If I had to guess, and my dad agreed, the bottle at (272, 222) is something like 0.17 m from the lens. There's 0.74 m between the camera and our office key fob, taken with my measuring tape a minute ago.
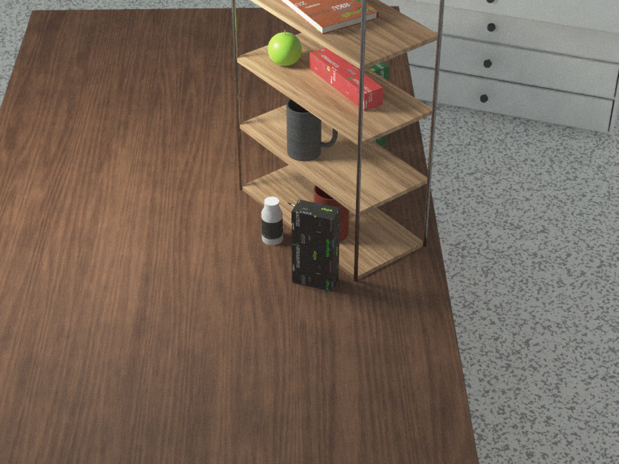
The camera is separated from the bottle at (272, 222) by 2.47 m.
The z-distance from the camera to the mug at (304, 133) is 2.41 m.
